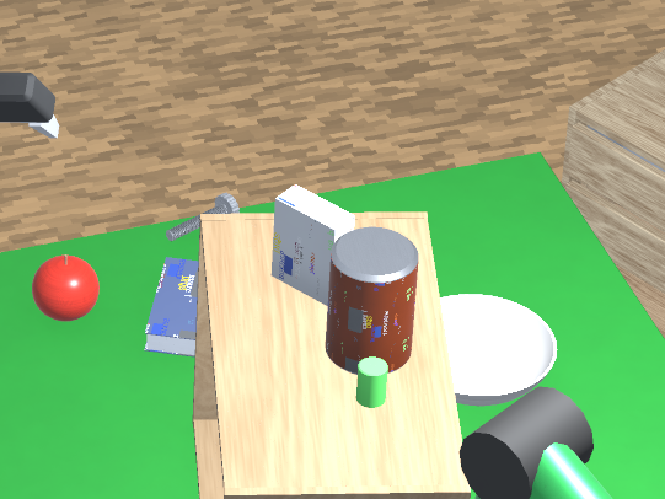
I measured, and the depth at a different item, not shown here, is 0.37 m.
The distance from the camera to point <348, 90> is 5.76 m.
